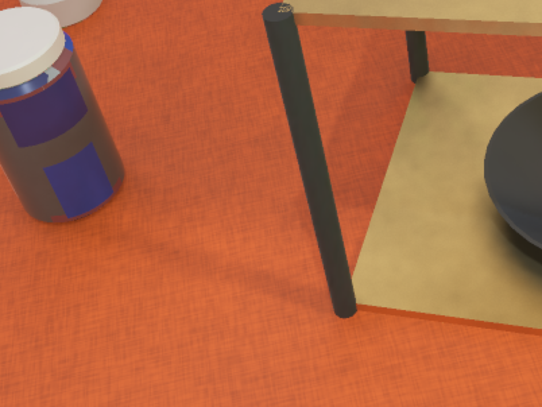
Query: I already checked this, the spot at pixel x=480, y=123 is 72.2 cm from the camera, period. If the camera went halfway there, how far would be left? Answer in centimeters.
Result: 36.1 centimeters
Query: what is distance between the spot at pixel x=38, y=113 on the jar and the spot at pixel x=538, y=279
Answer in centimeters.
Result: Approx. 35.2 centimeters
